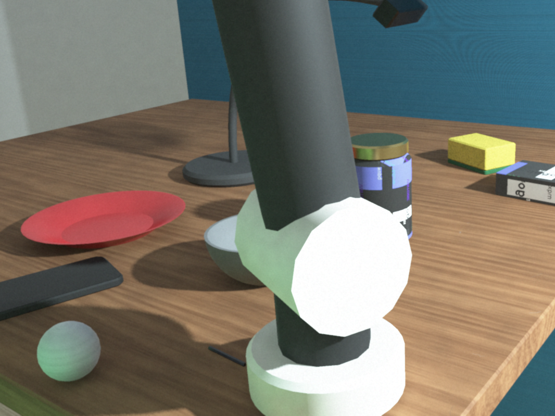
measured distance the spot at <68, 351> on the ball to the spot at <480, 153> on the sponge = 62.2 cm
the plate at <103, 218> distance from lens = 79.7 cm
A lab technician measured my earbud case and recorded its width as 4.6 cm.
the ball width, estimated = 4.2 cm
